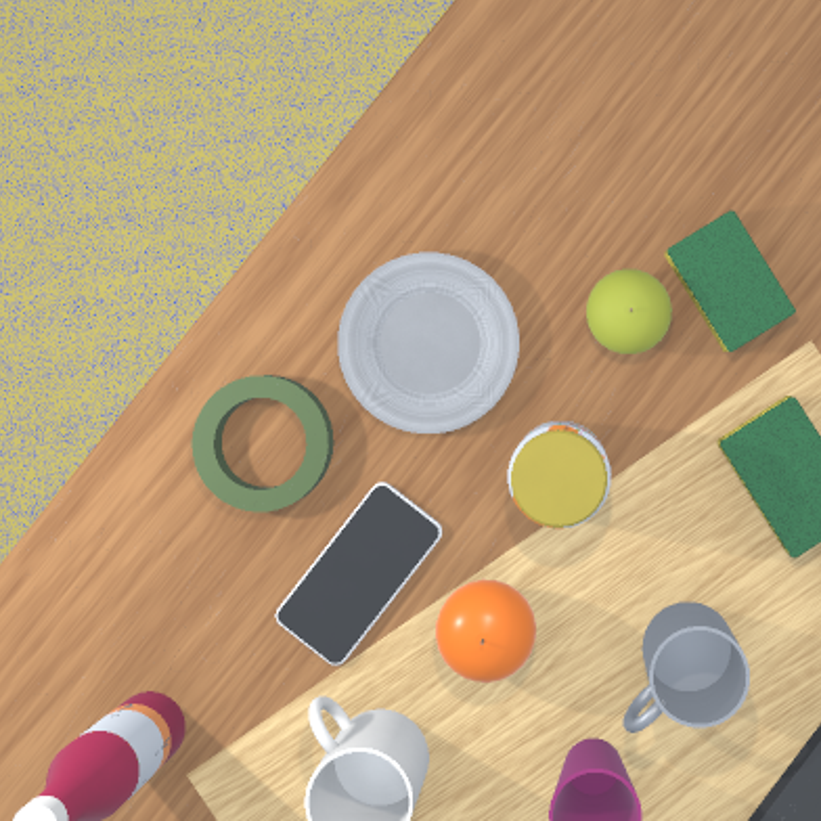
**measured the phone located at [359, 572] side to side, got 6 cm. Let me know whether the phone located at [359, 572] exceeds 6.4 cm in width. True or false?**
false

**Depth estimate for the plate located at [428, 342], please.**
approximately 96.4 cm

